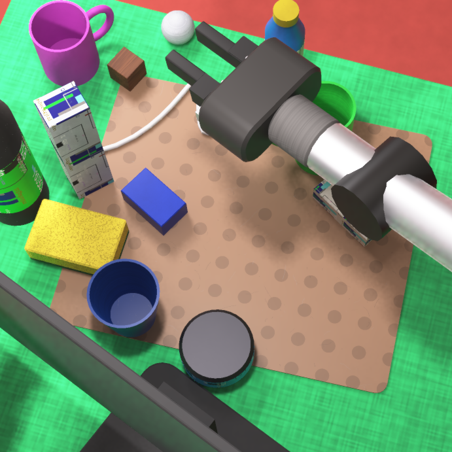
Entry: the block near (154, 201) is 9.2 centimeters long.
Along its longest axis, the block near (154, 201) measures 9.2 centimeters.
